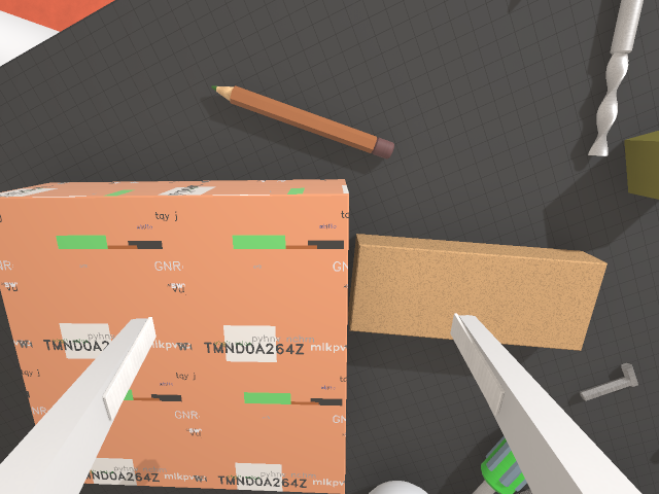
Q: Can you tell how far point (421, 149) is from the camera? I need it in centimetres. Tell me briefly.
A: Roughly 24.9 cm from the viewpoint.
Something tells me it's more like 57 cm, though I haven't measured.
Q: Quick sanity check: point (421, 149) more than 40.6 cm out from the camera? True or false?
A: False.
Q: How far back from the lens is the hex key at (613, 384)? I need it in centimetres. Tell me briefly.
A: About 29.2 cm from the camera.
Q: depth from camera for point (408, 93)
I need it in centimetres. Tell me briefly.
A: Roughly 24 cm from the viewpoint.
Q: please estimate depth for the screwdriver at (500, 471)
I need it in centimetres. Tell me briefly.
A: 29.2 cm.
